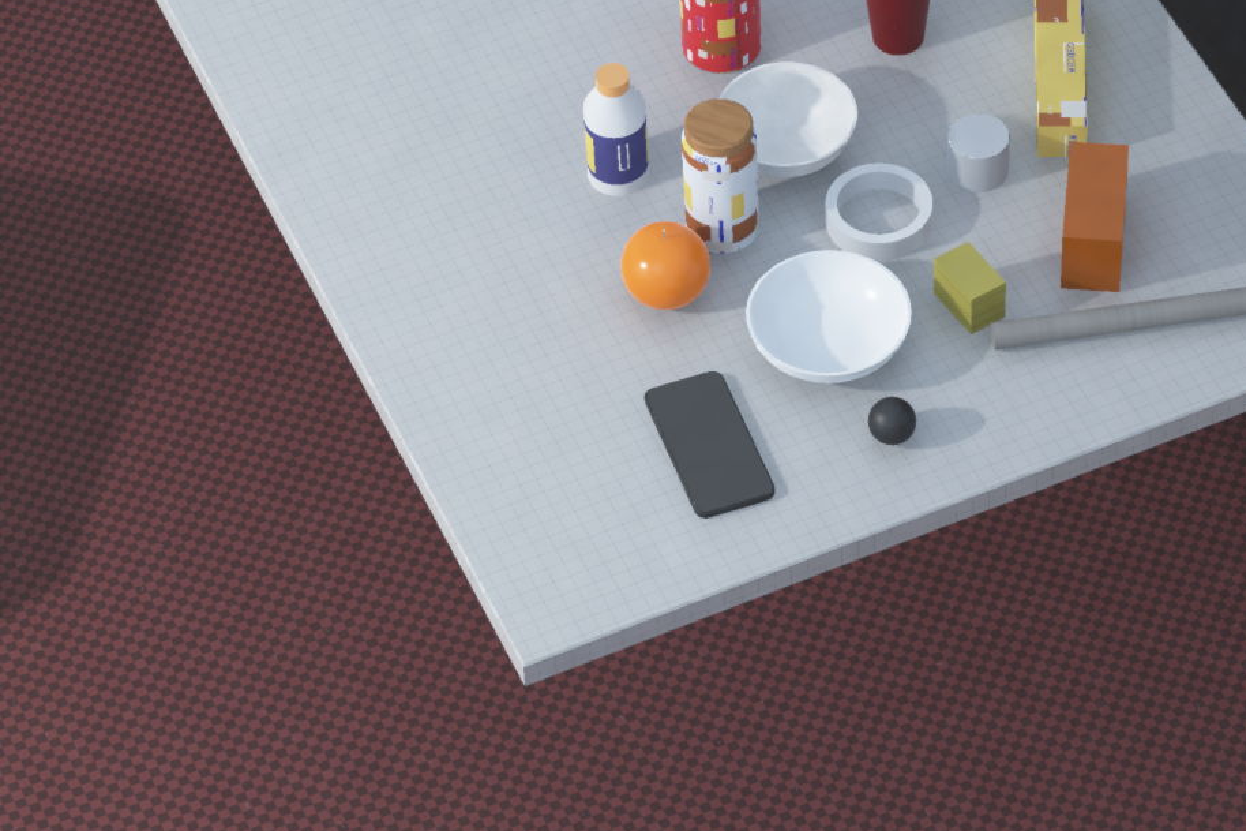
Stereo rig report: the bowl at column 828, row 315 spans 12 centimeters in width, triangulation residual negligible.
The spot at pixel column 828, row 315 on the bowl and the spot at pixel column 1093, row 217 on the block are 21 centimeters apart.
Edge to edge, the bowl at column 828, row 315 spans 12 centimeters.
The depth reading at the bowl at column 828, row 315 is 373 centimeters.
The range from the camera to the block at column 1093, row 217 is 372 centimeters.
